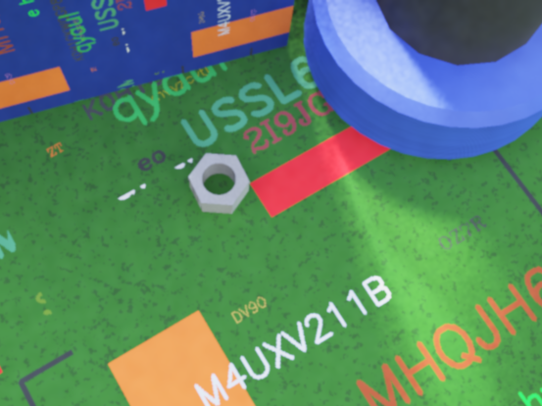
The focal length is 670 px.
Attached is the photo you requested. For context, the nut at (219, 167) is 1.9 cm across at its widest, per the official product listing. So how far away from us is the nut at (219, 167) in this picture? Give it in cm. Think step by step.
Physical size ≈ 1.9 cm (given)
Endpoints: (189, 181), (247, 185)
Apparent size = √((247 - 189)² + (185 - 181)²) = 58 px
Distance from the camera = focal length · physical size / apparent size = 670 · 1.9 / 58 = 21.9 cm
